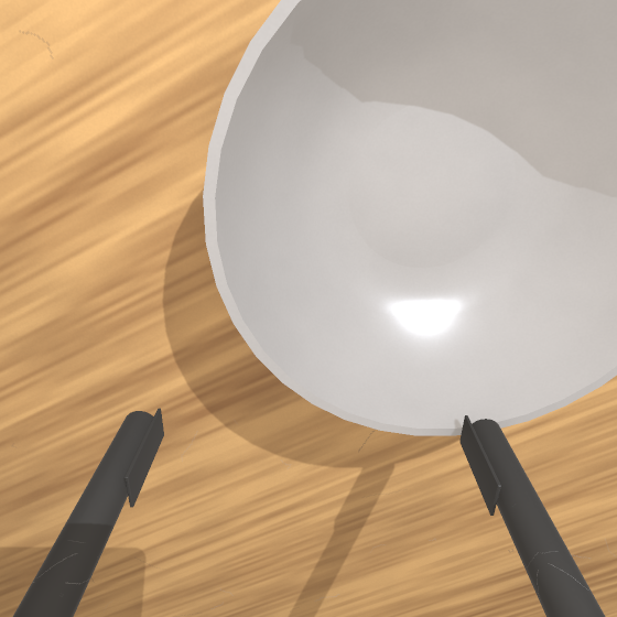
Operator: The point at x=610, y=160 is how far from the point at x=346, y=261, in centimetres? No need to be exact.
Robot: 9 centimetres
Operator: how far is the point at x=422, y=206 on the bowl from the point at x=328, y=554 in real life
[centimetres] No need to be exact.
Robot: 19 centimetres
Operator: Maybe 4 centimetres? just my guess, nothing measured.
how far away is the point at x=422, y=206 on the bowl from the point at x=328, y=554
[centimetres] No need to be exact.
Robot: 19 centimetres
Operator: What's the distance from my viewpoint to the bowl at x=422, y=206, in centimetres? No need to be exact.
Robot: 17 centimetres
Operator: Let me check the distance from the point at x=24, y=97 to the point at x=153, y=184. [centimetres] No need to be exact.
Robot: 5 centimetres
